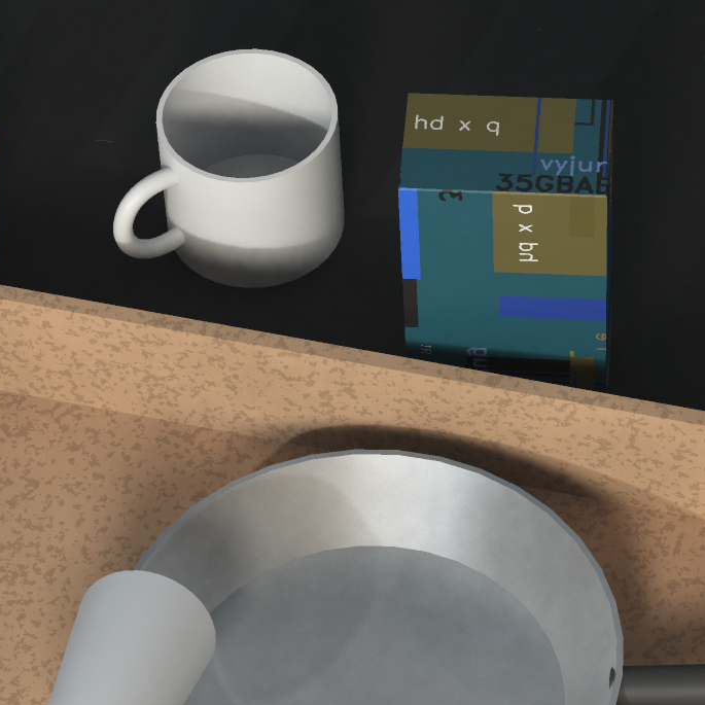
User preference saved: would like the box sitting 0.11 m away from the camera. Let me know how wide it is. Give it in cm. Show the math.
Distance from the camera ≈ 204.9 cm
Edge pixels: (401, 241), (612, 244)
Span in the image = √((612 - 401)² + (244 - 241)²) = 211 px
Focal length ≈ 4360 px
Physical span = distance from the camera × span in the image / focal length = 204.9 × 211 / 4360 = 9.9 cm
